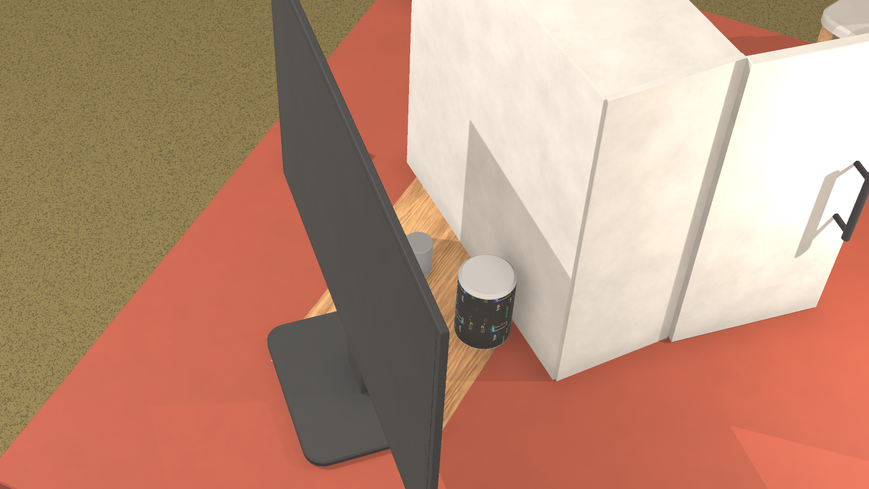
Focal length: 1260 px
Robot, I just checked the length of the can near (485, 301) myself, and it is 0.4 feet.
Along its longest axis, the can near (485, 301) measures 0.4 feet.
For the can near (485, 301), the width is 0.2 feet.
